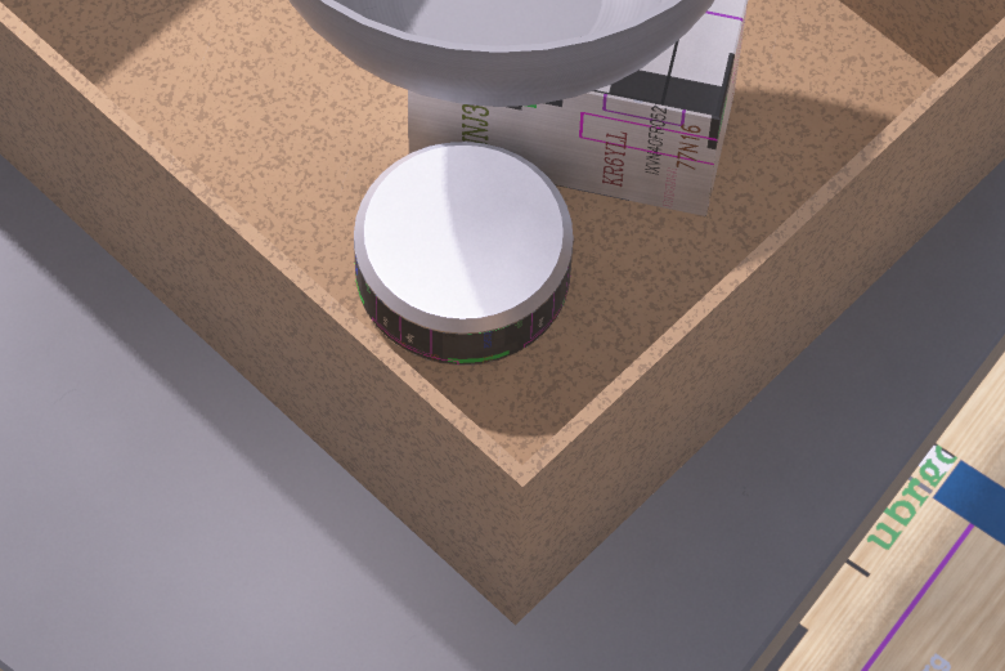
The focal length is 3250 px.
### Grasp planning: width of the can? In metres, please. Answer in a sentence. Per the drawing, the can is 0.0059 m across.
About 0.08 m, going by the photo. Is 0.0059 m a typo?

